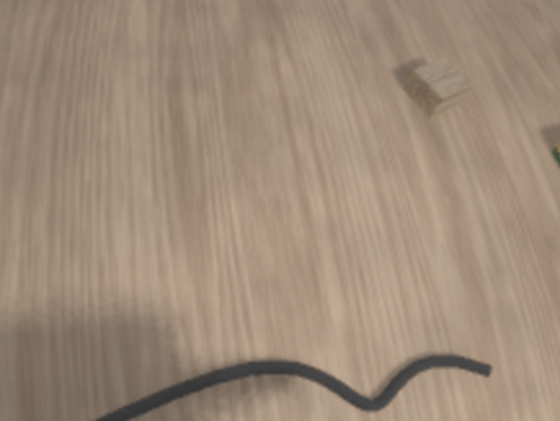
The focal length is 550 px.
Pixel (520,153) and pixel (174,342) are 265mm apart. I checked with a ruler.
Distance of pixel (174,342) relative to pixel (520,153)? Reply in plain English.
Straight line: 265mm.

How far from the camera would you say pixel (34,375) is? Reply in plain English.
The depth is 225mm.

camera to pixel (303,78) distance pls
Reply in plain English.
Depth: 349mm.

